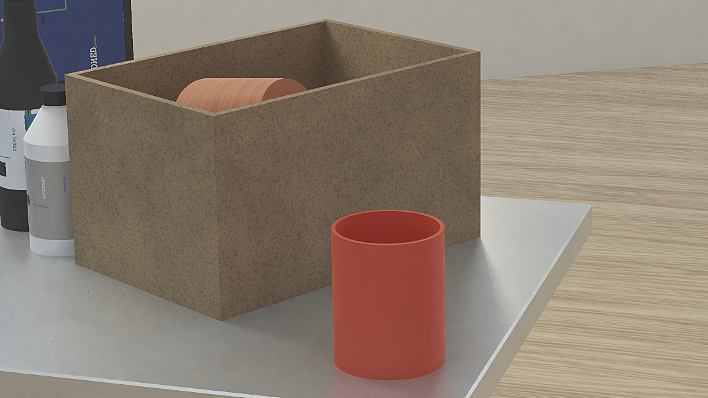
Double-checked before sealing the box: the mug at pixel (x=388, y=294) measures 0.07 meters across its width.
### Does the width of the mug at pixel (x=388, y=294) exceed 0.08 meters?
no

